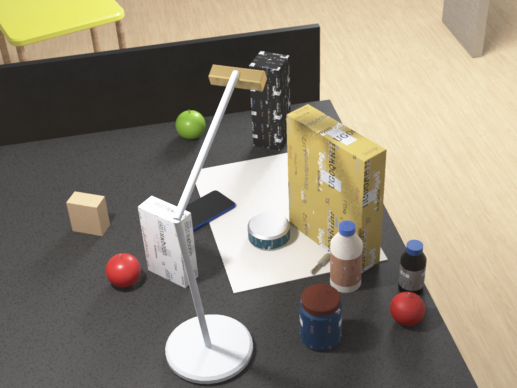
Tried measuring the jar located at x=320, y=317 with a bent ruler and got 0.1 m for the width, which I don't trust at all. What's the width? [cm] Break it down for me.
Distance ≈ 143.5 cm
Endpoints: (300, 317), (341, 317)
Size in pixels = 341 − 300 = 41 px
Focal length ≈ 850 px
Real size = distance × size in pixels ÷ focal length = 143.5 × 41 ÷ 850 = 6.9 cm
